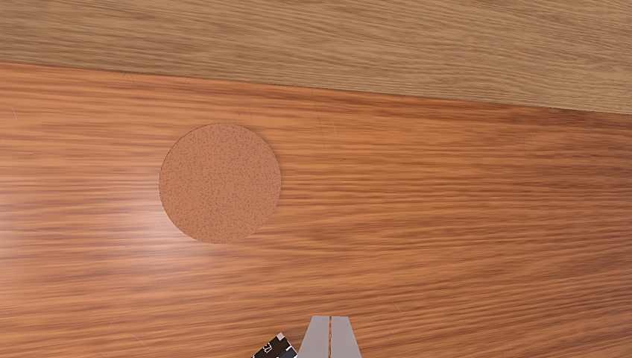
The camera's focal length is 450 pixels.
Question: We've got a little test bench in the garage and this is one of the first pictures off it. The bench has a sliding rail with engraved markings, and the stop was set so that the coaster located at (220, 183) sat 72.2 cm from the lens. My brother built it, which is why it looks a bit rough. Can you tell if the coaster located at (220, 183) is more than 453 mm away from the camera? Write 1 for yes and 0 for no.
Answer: 1

